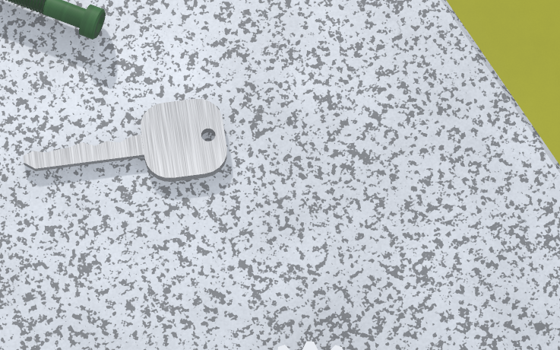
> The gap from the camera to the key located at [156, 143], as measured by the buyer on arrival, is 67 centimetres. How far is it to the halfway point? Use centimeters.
33.5 centimetres
